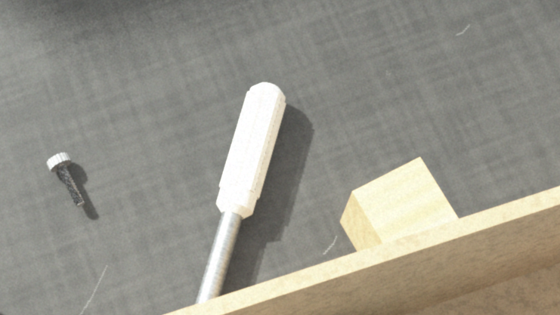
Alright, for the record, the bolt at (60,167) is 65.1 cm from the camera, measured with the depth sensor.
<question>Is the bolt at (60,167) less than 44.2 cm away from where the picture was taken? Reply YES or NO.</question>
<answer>NO</answer>
